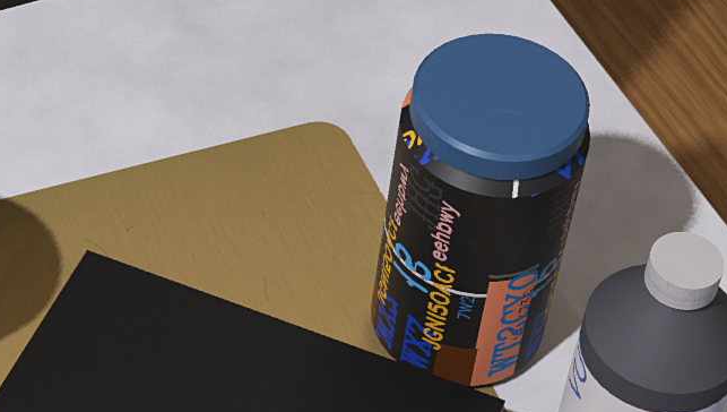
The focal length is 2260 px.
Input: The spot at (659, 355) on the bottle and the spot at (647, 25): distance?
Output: 136.2 cm
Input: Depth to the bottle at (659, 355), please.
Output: 90.5 cm
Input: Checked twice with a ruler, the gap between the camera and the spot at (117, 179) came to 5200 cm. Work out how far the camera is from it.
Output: About 108.7 cm, going by the photo. Is 5200 cm a typo?
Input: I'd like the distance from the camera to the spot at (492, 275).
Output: 95.8 cm
